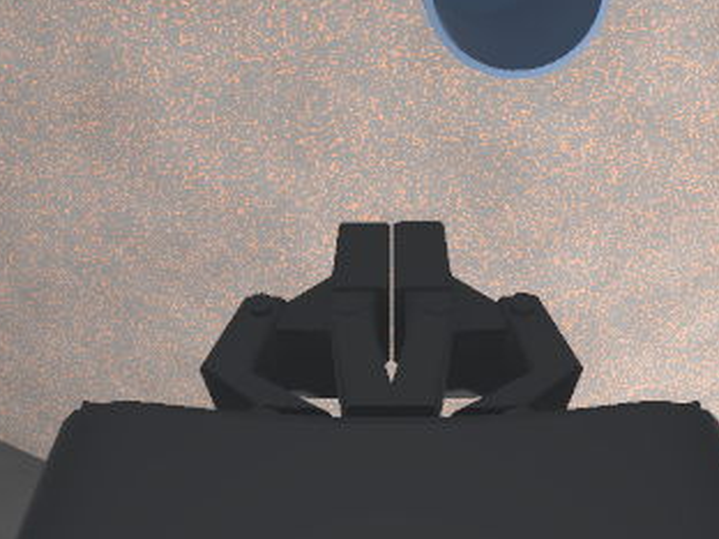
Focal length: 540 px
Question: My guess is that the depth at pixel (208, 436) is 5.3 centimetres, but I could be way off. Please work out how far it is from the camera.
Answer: 6.4 centimetres

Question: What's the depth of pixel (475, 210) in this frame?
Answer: 31.3 centimetres

